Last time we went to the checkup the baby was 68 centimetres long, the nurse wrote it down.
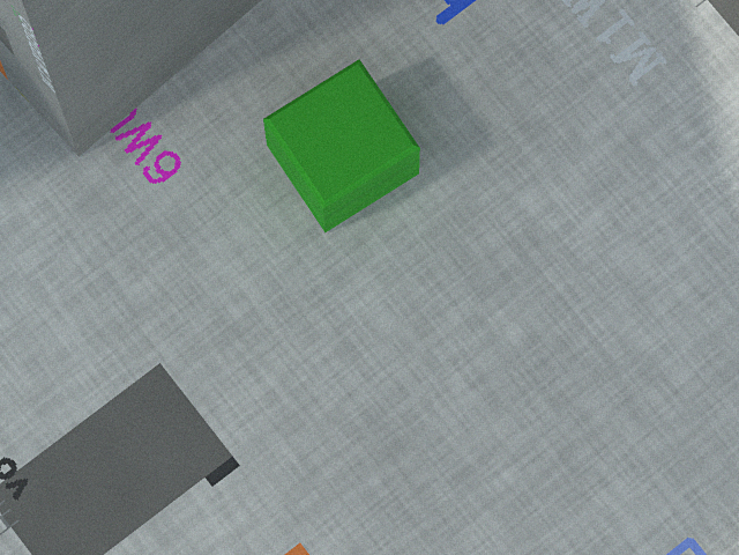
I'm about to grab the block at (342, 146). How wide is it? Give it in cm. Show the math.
Distance from the camera ≈ 84.4 cm
Endpoints: (289, 179), (394, 112)
Apparent size = √((394 - 289)² + (179 - 112)²) = 125 px
Focal length ≈ 2930 px
Physical size = distance from the camera · apparent size / focal length = 84.4 · 125 / 2930 = 3.6 cm
